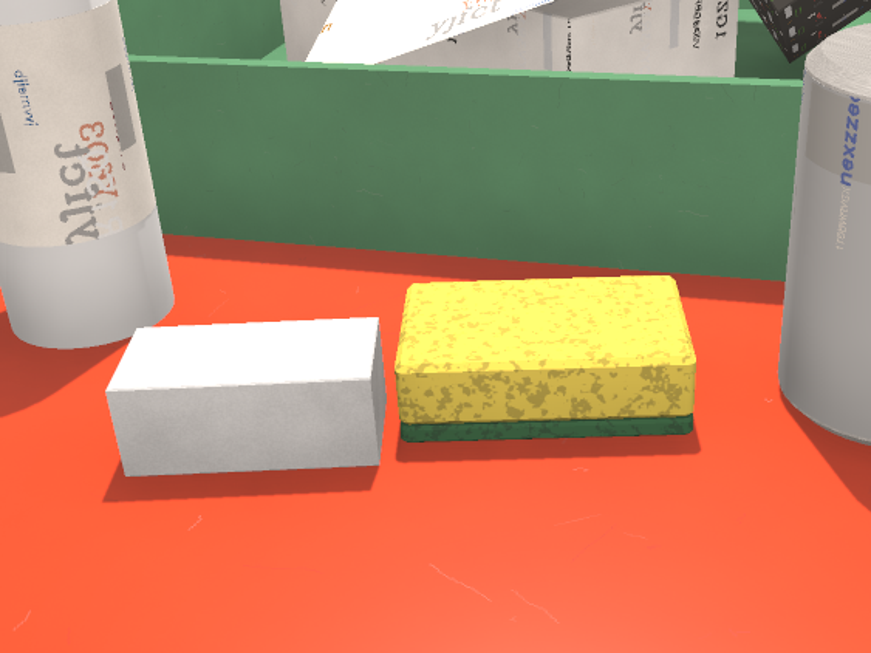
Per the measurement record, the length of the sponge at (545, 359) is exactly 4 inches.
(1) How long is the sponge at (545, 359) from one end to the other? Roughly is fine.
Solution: 4 inches.
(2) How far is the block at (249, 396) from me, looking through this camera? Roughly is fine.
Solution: ~16 inches.
